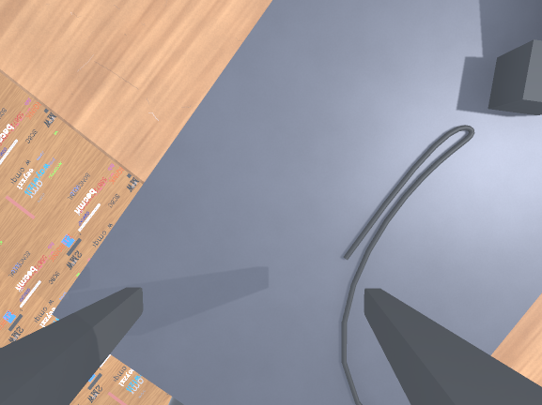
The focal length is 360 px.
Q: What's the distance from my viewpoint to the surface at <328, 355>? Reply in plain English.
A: The distance from the camera to the surface at <328, 355> is 213 mm.
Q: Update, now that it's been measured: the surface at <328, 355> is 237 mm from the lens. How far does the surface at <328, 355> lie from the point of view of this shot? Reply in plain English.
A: The surface at <328, 355> has a depth from the camera of 237 mm.
